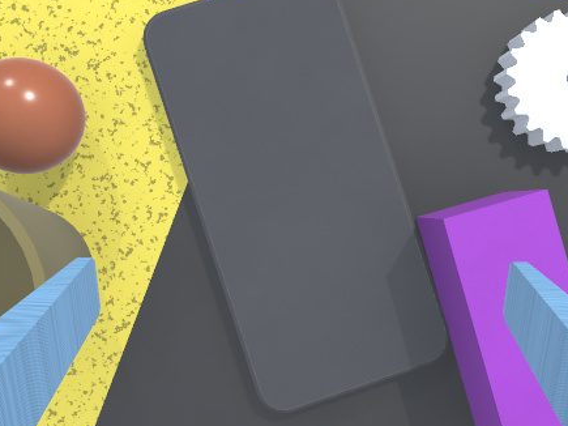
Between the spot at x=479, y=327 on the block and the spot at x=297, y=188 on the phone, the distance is 8 centimetres.
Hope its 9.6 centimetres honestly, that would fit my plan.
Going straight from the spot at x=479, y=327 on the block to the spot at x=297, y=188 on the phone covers 8 centimetres.
